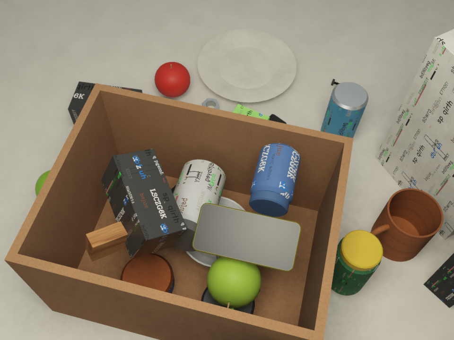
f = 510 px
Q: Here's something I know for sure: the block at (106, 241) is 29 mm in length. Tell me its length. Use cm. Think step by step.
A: Physical size ≈ 2.9 cm (your figure)
There's nothing to calculate: the length is 2.9 cm.
